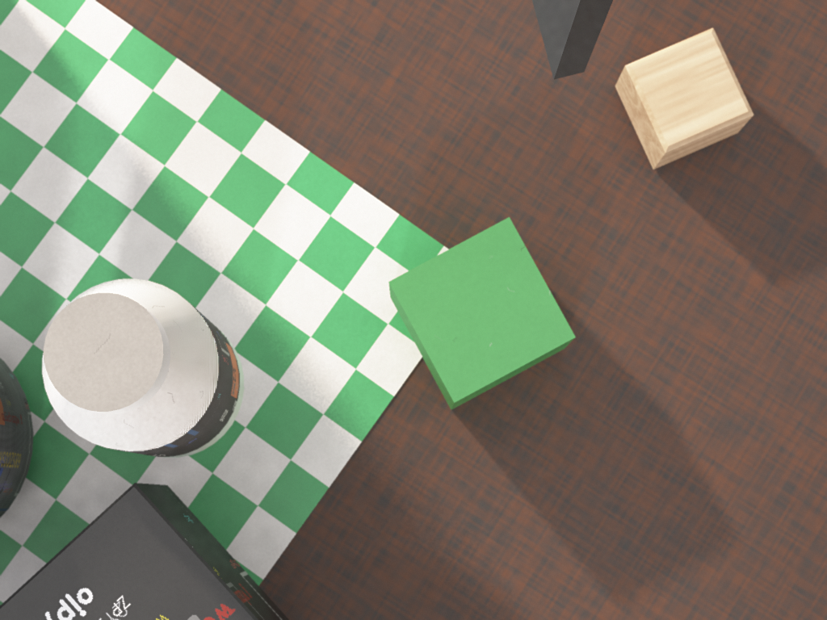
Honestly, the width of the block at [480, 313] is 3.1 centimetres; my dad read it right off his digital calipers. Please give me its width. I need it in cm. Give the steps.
True span ≈ 3.1 cm, as given
So the width is 3.1 cm.
